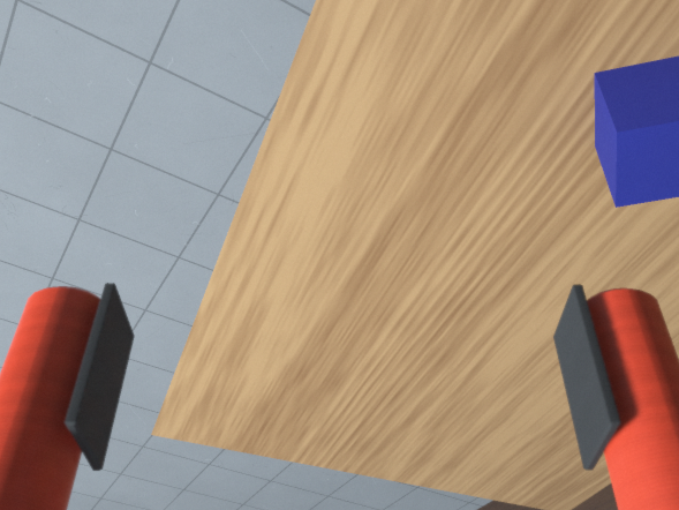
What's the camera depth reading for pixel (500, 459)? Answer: 50 centimetres
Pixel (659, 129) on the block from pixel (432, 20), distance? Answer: 8.8 centimetres
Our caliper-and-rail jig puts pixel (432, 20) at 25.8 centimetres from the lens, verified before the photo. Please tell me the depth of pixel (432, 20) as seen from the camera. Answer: 25.8 centimetres
